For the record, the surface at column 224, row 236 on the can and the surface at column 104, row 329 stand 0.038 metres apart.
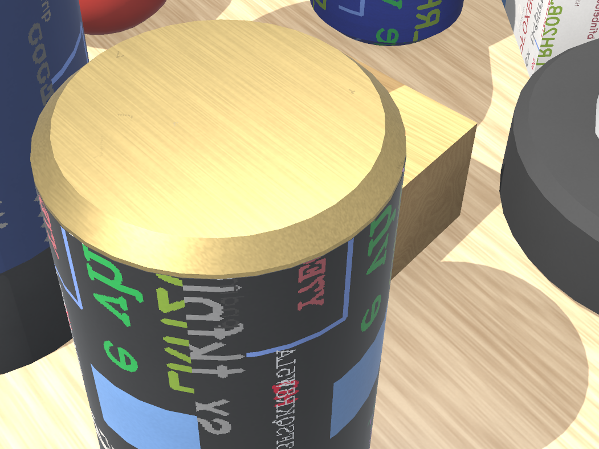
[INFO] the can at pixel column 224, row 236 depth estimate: 0.169 metres
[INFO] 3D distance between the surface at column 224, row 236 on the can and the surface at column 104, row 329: 0.038 metres
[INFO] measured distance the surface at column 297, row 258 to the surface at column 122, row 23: 0.267 metres
